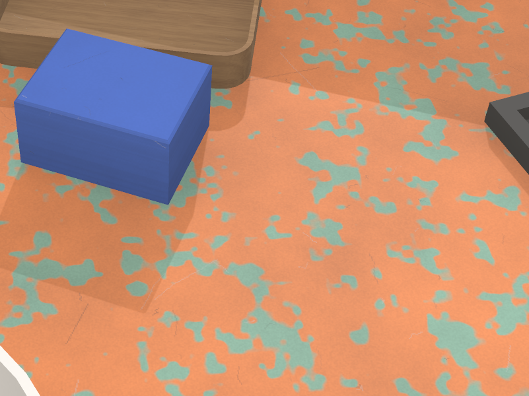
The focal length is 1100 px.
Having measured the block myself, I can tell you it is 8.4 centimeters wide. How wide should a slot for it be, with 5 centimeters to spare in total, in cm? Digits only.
13.4
